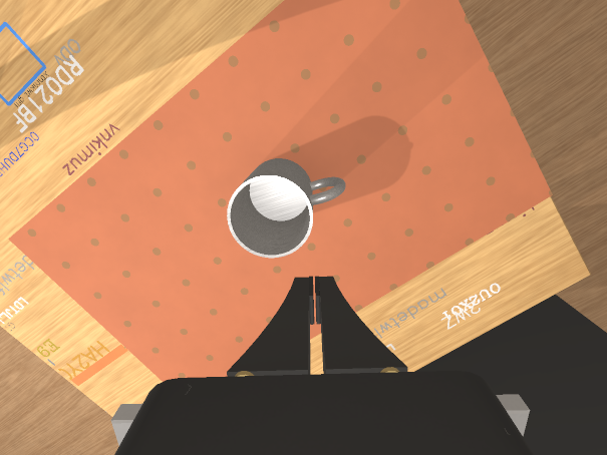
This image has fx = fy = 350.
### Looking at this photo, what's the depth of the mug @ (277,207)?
That's 17 inches.

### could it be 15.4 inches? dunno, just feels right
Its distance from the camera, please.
Estimated at 17 inches.

